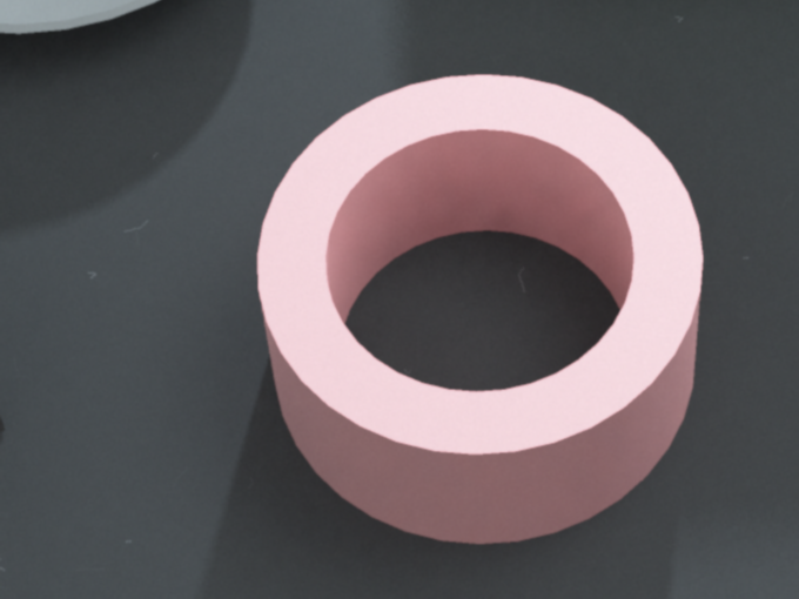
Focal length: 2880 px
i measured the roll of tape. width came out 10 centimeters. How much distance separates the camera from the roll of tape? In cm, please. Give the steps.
Real span: about 10.0 cm (from the question)
Opposite edges: (259, 292), (696, 325)
Apparent span = sqrt((696 - 259)^2 + (325 - 292)^2) = 438 px
Depth = focal length * real span / apparent span = 2880 * 10.0 / 438 = 65.8 cm
